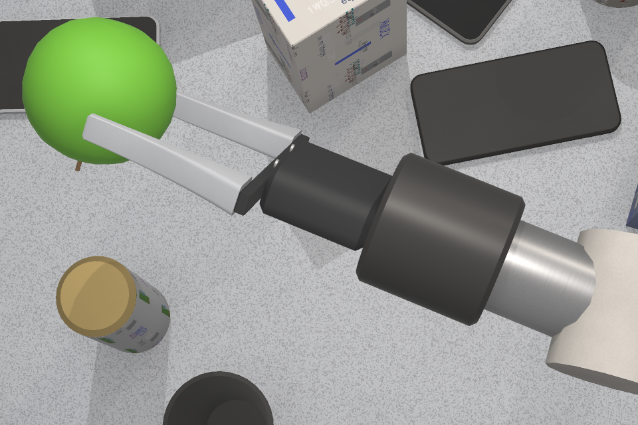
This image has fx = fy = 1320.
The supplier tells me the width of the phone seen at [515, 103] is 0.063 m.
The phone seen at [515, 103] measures 0.063 m across.
